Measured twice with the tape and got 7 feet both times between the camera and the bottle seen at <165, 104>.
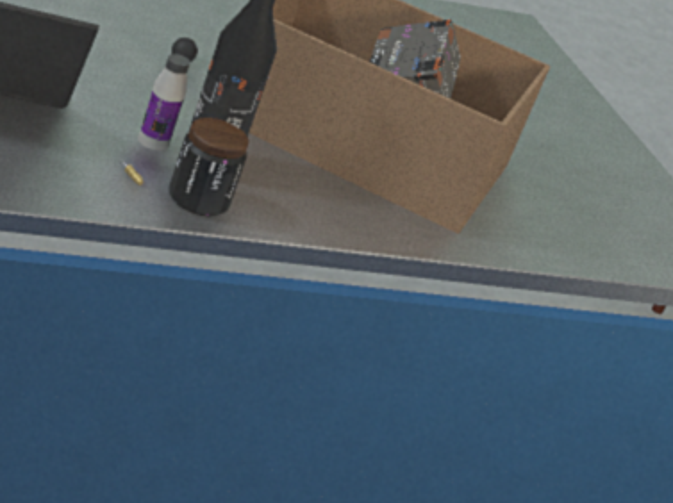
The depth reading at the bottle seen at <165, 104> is 7 feet.
